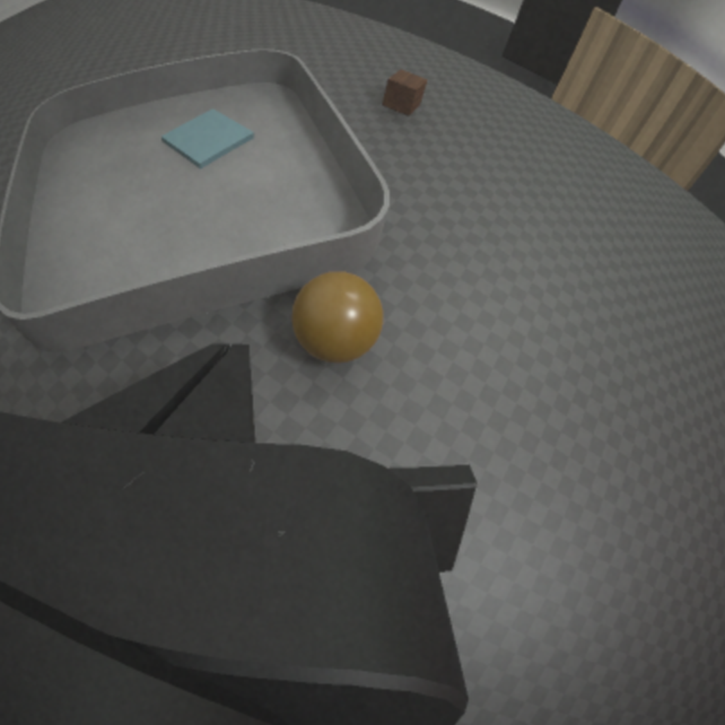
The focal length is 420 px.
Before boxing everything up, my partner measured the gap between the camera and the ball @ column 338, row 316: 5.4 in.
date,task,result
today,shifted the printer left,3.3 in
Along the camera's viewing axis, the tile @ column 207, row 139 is 7.9 in out.
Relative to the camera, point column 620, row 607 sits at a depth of 5.4 in.
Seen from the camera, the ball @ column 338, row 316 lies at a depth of 5.4 in.
